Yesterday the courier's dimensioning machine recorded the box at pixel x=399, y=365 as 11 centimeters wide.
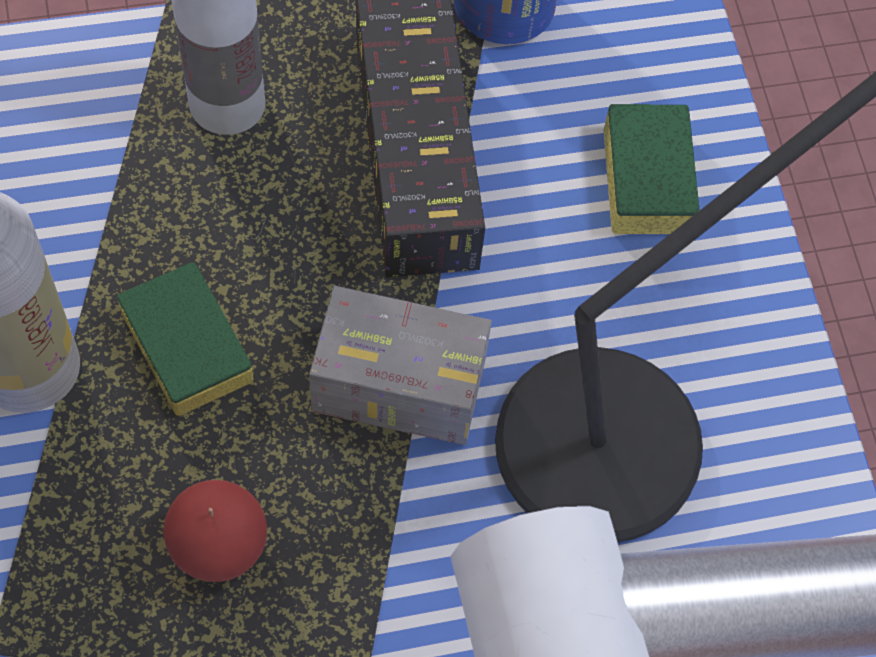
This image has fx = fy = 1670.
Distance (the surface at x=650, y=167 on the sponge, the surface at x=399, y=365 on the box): 25.8 centimeters
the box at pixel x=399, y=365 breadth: 11 centimeters
